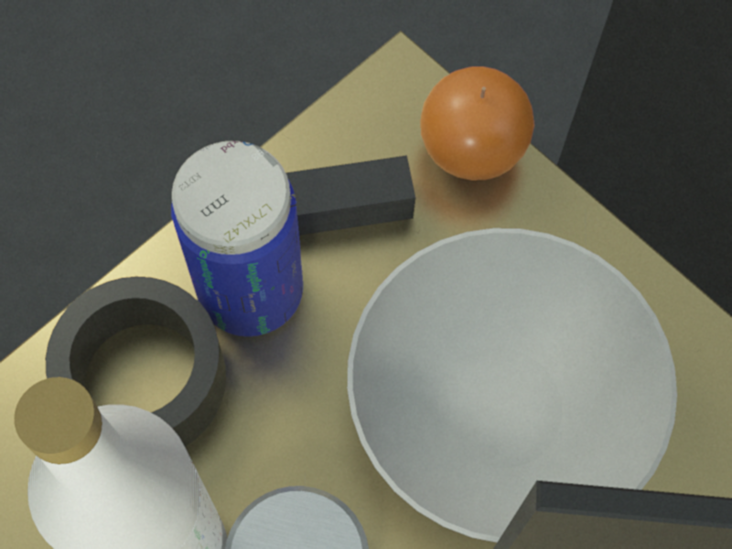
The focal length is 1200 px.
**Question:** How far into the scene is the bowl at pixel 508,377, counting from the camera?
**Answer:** 0.773 metres

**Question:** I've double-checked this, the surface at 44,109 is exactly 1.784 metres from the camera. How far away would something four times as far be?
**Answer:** 7.136 metres

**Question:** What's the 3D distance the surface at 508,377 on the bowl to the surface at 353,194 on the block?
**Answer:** 0.156 metres

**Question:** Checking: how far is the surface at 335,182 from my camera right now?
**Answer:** 0.794 metres

